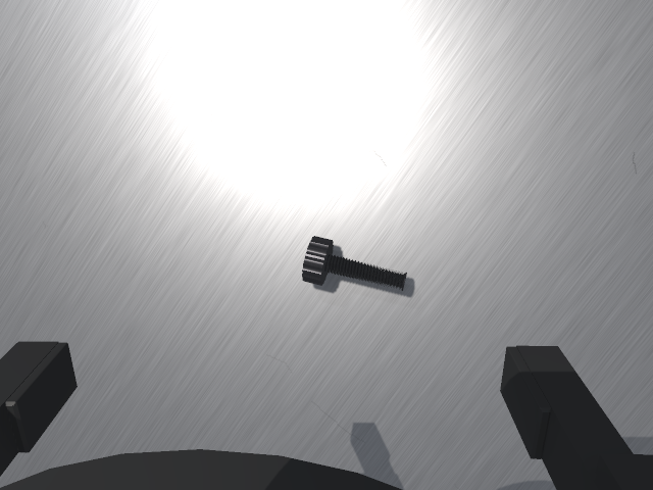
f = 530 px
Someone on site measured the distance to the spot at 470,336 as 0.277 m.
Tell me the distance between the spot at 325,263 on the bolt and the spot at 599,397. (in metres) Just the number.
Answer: 0.153
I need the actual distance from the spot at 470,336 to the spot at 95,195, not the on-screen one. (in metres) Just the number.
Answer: 0.227
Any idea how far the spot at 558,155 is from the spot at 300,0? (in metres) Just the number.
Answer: 0.159
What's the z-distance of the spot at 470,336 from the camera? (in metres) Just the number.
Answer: 0.277
